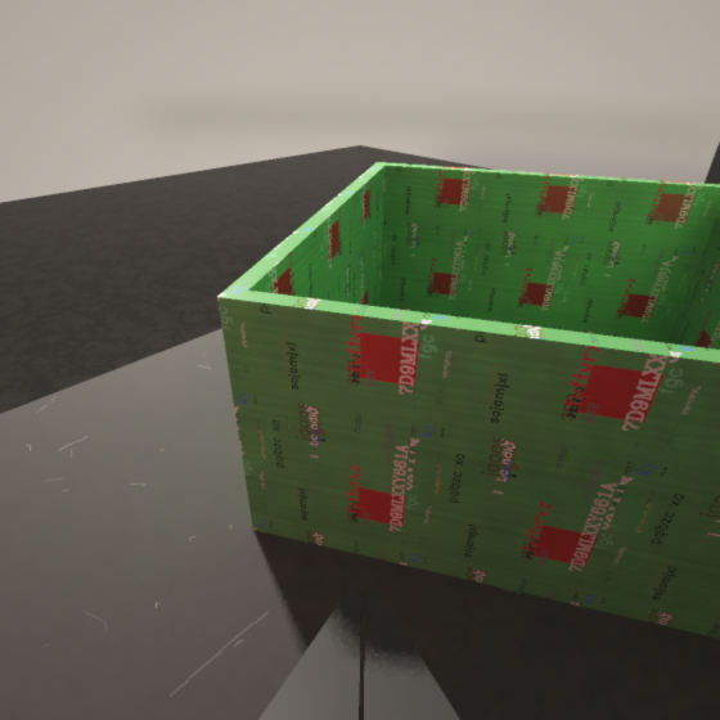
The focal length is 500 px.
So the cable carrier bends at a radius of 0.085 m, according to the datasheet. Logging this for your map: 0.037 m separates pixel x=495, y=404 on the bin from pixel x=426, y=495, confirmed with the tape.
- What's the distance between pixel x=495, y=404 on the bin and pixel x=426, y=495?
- 0.037 m.
